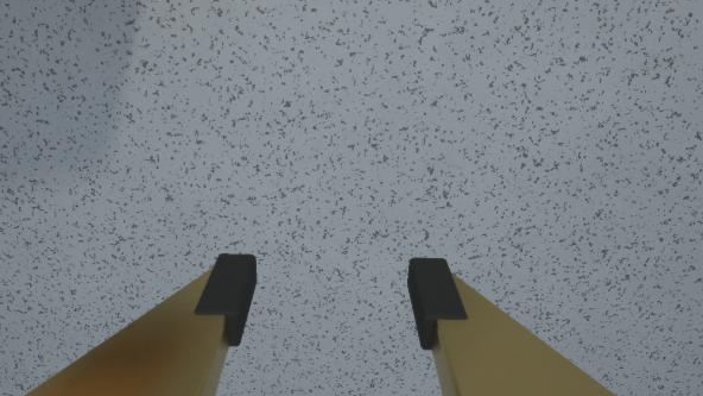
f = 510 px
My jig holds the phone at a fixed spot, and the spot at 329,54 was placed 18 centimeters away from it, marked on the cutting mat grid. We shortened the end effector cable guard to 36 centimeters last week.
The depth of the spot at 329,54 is 18 centimeters.
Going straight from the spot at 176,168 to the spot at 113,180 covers 3 centimeters.
